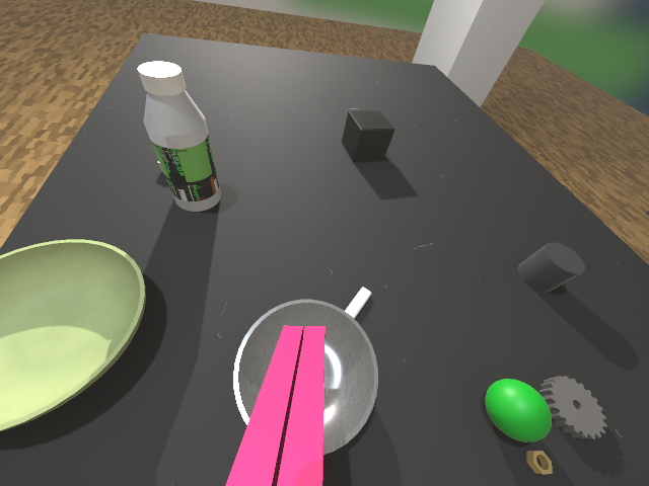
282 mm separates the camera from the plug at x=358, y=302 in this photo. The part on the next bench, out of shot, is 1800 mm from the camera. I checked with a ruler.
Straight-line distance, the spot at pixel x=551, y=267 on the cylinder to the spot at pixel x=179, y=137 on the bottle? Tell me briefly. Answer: I get 434 mm.
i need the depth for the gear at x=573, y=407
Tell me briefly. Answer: That's 242 mm.
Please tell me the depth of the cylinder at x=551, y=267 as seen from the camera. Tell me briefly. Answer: That's 311 mm.
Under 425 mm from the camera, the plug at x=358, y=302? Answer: Yes
